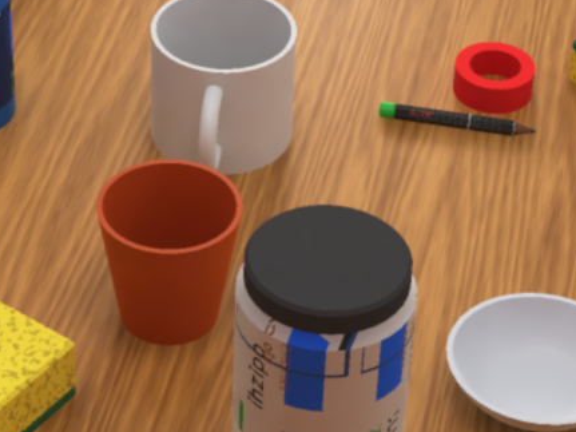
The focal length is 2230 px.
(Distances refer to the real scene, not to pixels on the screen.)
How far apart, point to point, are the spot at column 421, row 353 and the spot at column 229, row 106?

Roughly 190mm

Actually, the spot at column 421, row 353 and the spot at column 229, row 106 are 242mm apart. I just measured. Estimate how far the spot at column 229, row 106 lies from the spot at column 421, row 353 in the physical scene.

242mm

